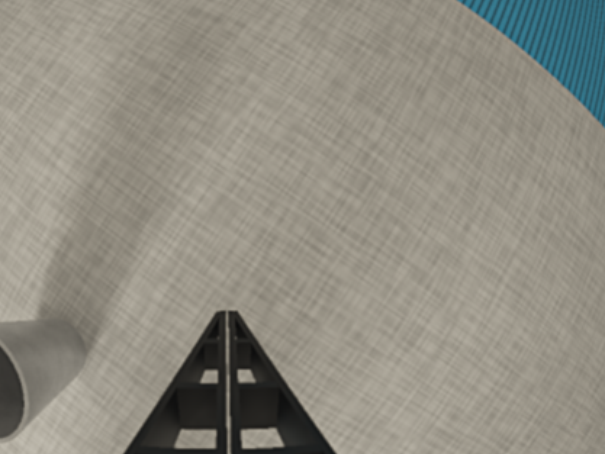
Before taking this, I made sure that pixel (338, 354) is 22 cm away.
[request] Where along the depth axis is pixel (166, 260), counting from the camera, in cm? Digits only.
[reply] 21.3
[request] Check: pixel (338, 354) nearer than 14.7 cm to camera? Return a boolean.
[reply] False
